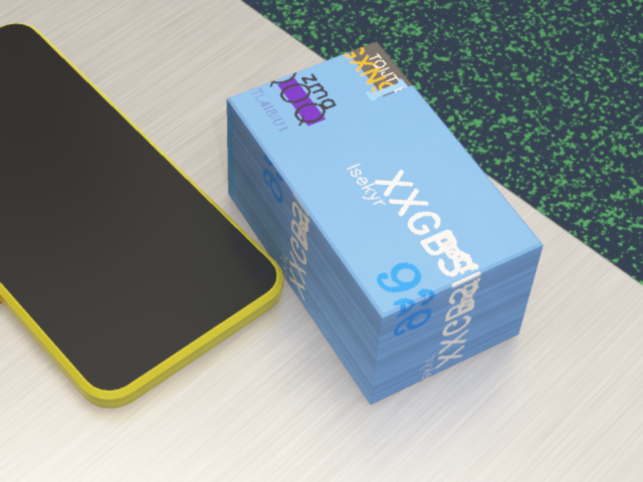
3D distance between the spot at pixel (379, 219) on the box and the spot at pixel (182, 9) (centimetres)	16
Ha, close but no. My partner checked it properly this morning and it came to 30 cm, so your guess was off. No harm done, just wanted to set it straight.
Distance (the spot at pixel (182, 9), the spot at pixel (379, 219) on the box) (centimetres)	30
